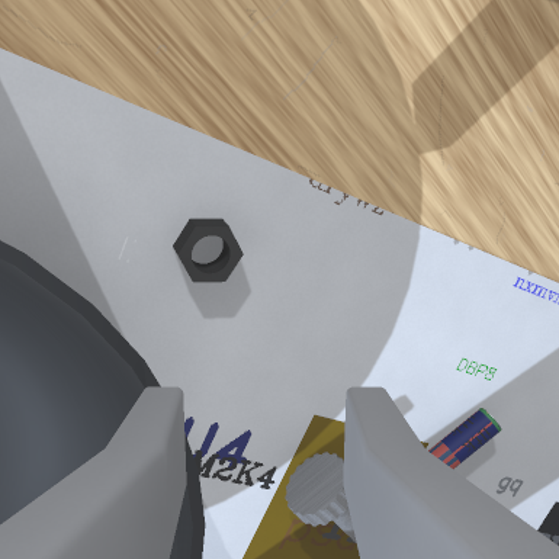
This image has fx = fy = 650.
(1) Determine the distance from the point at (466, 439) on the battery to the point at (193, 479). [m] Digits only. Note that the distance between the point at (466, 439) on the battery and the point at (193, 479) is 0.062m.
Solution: 0.062
